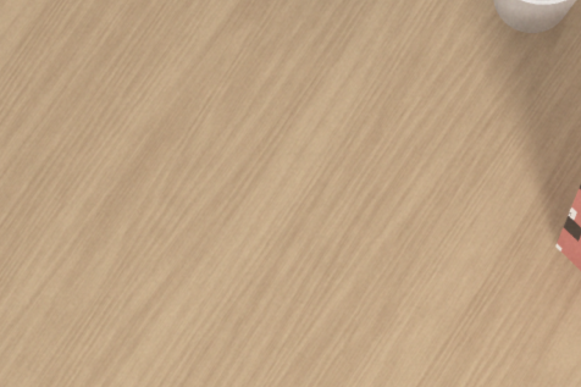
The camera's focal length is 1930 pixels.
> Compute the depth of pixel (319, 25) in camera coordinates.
1.37 metres.
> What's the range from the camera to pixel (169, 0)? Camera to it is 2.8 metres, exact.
2.8 metres.
